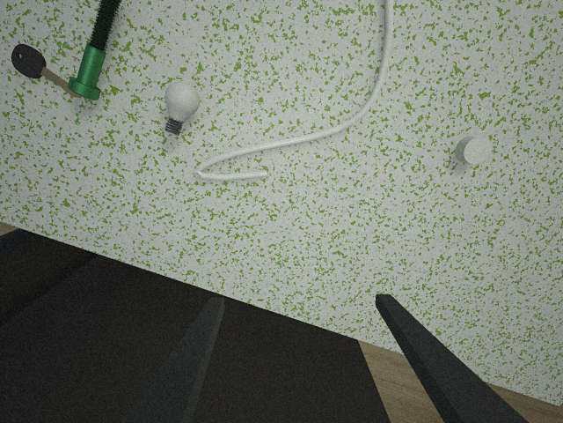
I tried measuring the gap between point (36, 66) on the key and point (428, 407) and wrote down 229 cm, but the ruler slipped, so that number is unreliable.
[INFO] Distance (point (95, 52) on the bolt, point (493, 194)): 34 cm
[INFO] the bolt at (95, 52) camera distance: 18 cm
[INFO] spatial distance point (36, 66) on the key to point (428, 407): 225 cm
